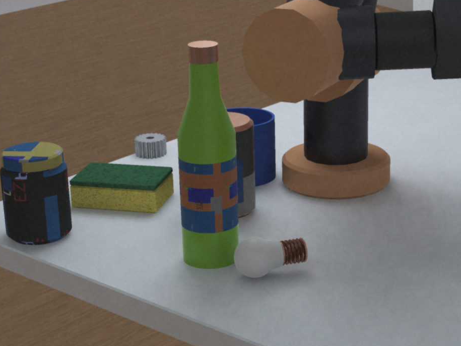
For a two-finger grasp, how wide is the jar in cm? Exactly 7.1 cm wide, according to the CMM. 7.1 cm
